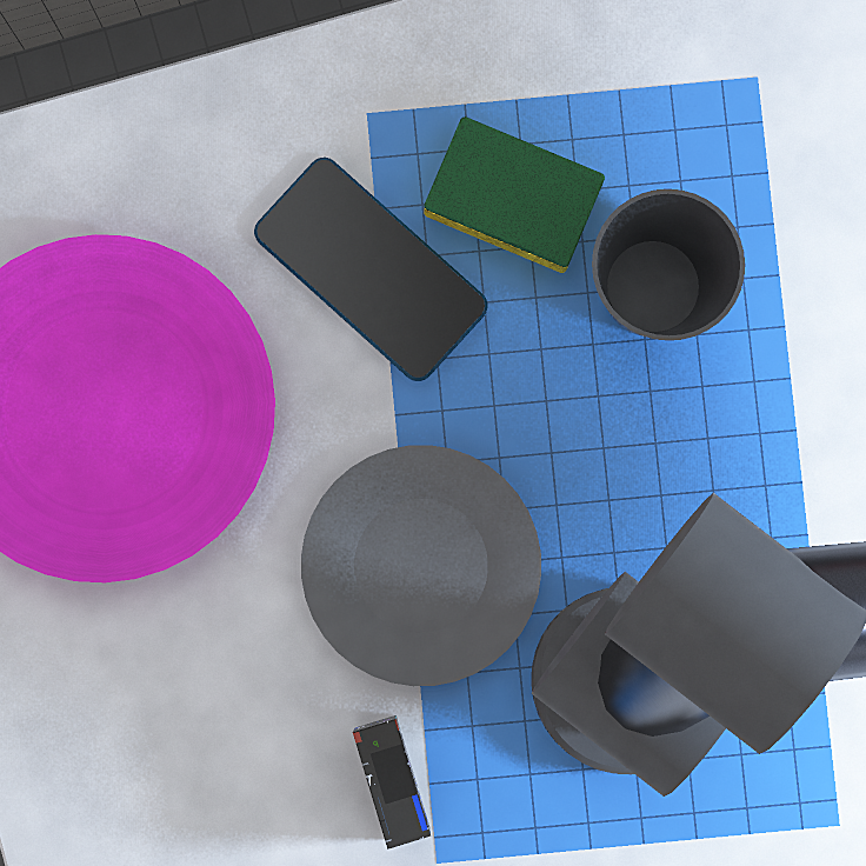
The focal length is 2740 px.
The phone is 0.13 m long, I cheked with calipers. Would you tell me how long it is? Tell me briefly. 0.13 m.
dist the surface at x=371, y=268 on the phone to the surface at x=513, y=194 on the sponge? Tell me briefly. 0.09 m
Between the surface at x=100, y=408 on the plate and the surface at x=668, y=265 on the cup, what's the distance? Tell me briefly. I get 0.33 m.
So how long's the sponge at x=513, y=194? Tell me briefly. 0.09 m end to end.
